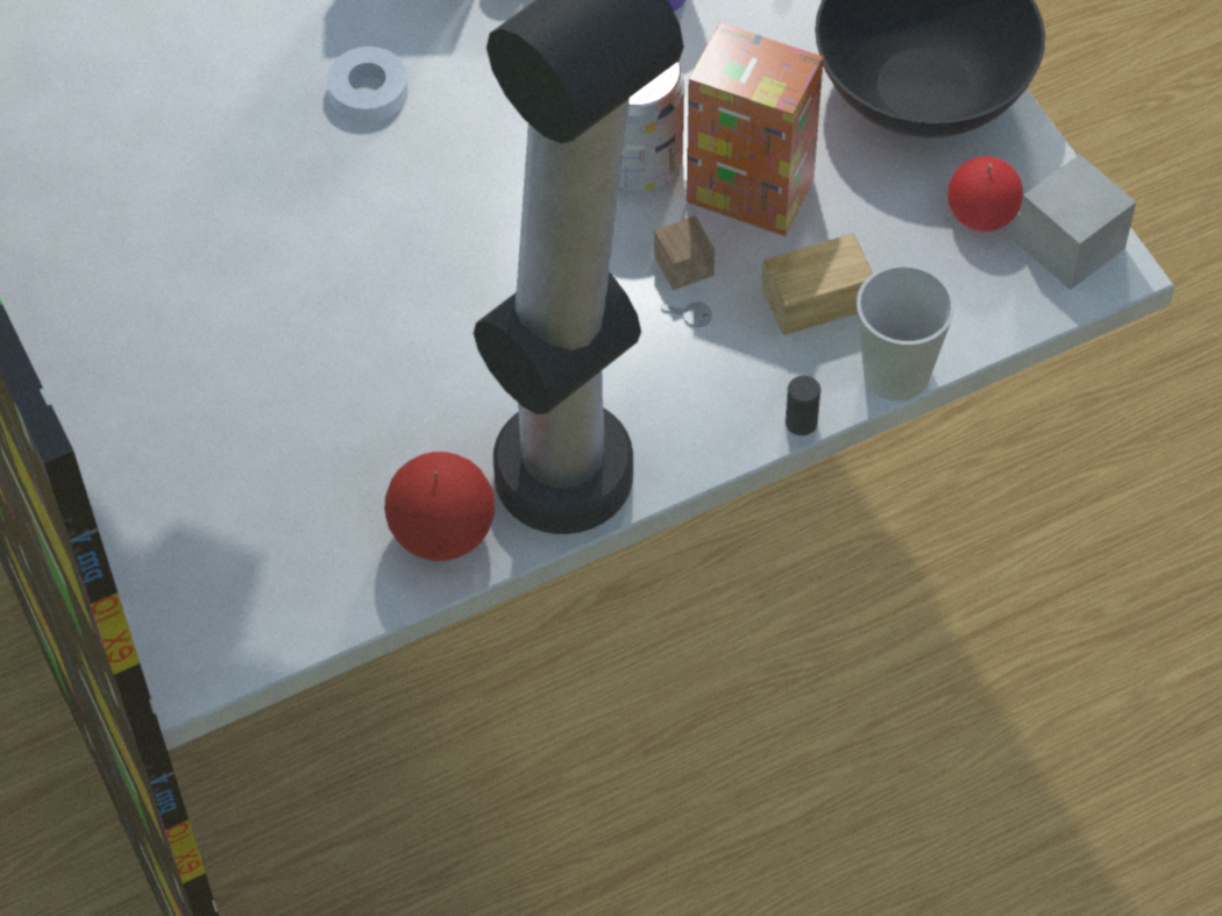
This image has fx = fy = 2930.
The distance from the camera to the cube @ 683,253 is 2.35 meters.
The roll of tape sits 2.49 meters from the camera.
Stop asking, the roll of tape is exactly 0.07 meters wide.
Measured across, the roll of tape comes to 0.07 meters.
